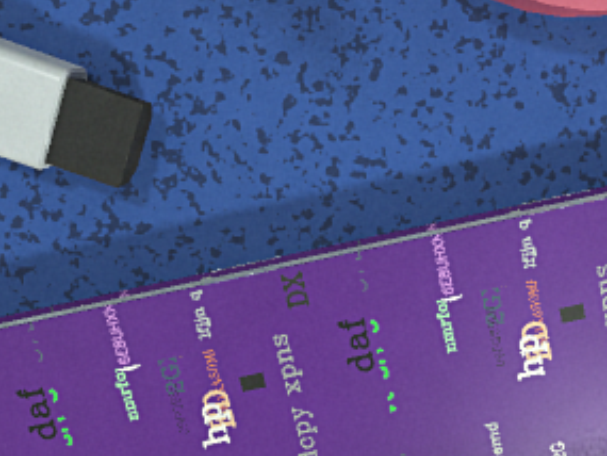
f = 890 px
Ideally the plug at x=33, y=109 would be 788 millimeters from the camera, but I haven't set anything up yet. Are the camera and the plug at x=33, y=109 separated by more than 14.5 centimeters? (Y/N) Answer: Y
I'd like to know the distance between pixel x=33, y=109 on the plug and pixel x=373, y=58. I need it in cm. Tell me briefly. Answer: Approximately 7.7 centimeters.
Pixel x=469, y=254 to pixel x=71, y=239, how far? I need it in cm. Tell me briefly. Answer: Just about 9.7 centimeters.
